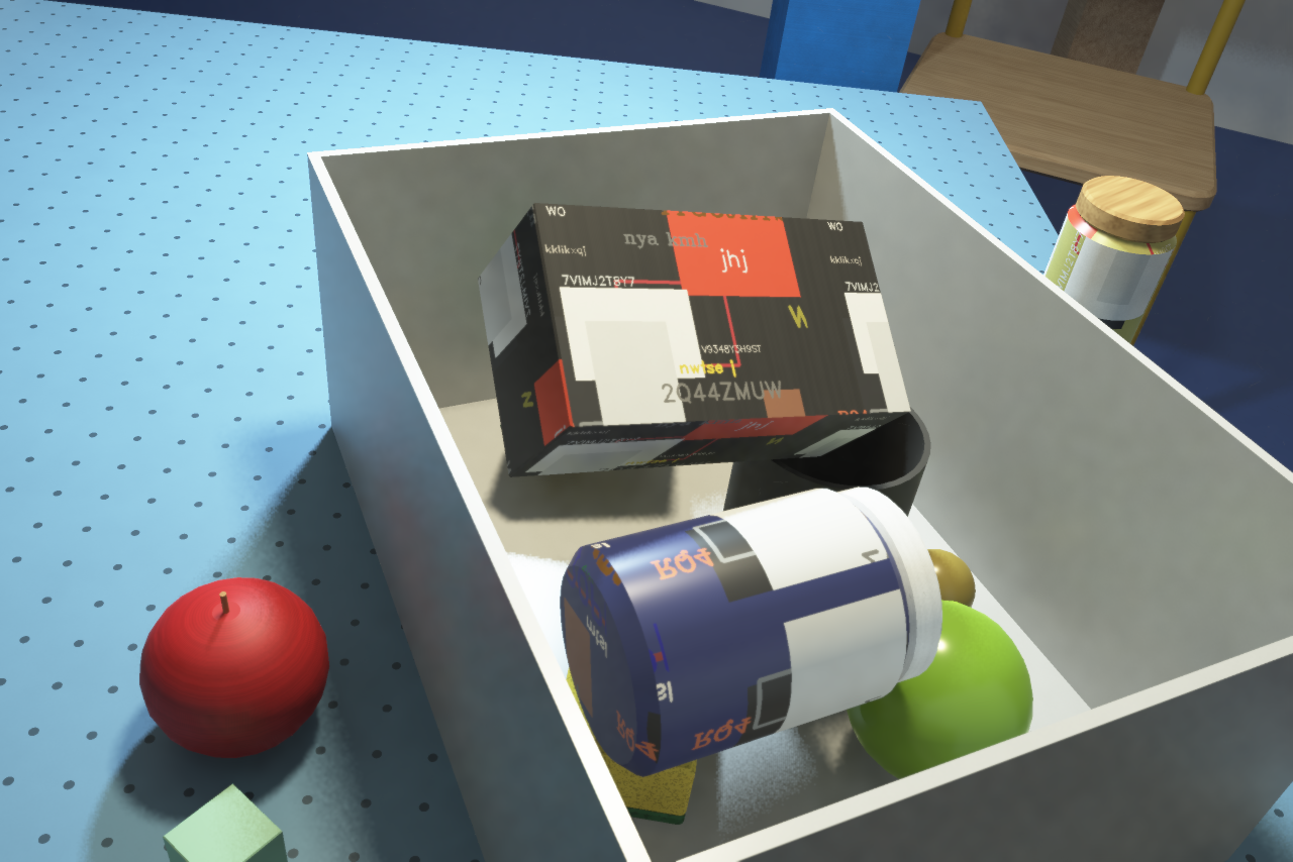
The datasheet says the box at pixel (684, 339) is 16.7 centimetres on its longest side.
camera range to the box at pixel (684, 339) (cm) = 42.1
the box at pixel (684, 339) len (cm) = 16.7
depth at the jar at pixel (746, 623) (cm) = 37.2
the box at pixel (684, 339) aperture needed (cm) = 10.5
